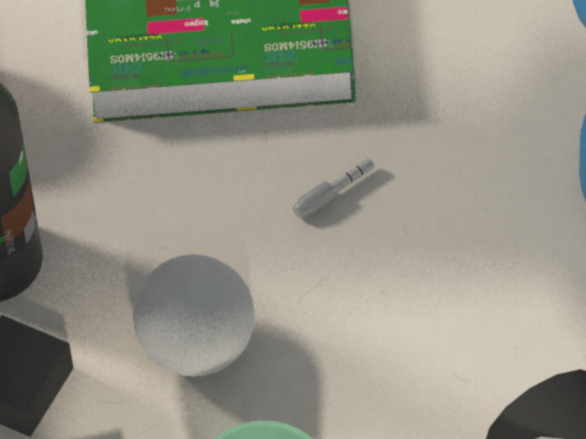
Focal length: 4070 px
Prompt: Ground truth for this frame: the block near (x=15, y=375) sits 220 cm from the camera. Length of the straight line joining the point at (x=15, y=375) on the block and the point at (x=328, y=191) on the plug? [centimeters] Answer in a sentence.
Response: As the crow flies, the point at (x=15, y=375) on the block to the point at (x=328, y=191) on the plug is 21 cm.

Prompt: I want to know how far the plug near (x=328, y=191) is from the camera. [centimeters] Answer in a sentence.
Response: The plug near (x=328, y=191) sits 227 cm from the camera.

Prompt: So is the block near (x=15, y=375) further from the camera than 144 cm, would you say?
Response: Yes.

